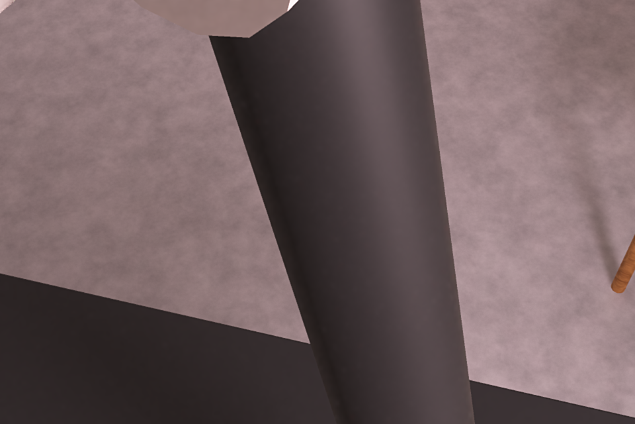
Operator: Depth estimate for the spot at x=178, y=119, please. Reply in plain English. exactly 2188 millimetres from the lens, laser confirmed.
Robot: The distance between the lens and the spot at x=178, y=119 is 2188 millimetres.
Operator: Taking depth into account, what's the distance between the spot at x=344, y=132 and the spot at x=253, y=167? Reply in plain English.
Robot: From the spot at x=344, y=132 to the spot at x=253, y=167 it is 43 millimetres.
